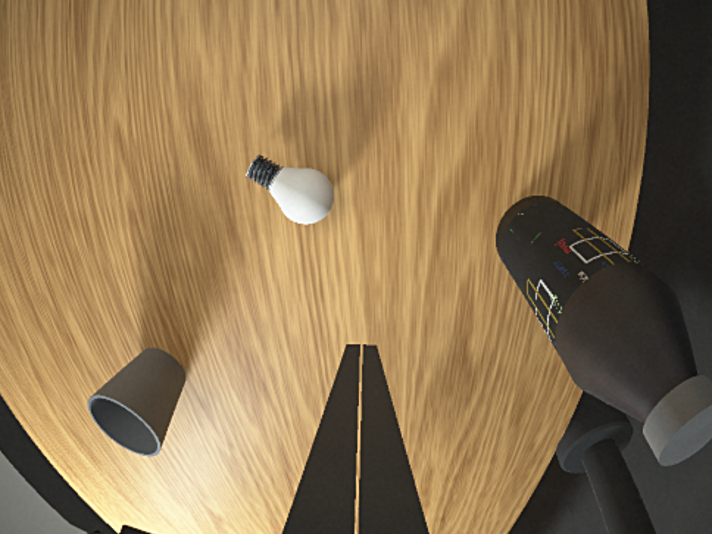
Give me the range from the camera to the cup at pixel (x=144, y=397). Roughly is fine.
24 cm.
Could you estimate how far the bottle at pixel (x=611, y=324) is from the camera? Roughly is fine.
11 cm.
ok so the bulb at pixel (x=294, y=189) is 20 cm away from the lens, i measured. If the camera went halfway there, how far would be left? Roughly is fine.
10 cm.
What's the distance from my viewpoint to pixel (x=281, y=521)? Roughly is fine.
44 cm.
